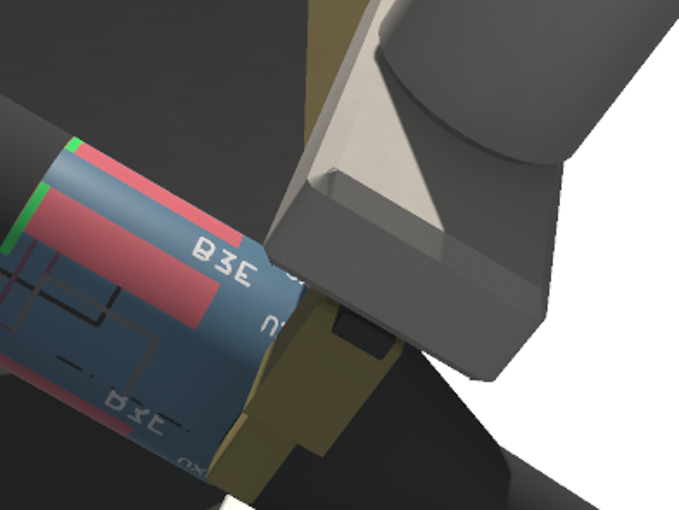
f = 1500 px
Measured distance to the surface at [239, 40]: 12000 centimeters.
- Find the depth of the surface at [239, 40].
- Roughly 251.5 centimeters. The 12000 centimeters figure must have the wrong number or unit.
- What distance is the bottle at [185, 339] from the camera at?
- 36.1 centimeters.
